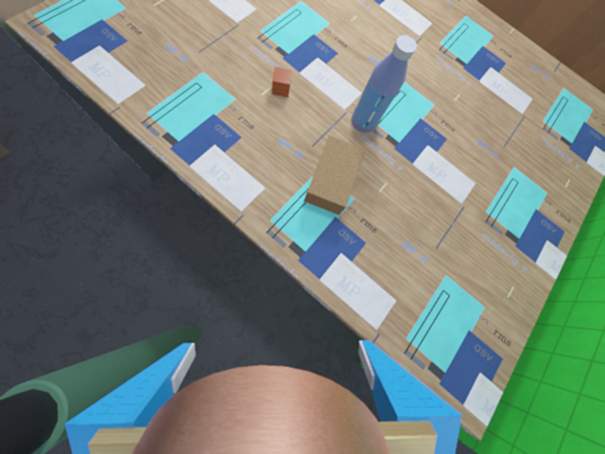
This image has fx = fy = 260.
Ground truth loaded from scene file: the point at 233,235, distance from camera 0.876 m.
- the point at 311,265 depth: 0.343 m.
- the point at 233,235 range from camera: 0.876 m.
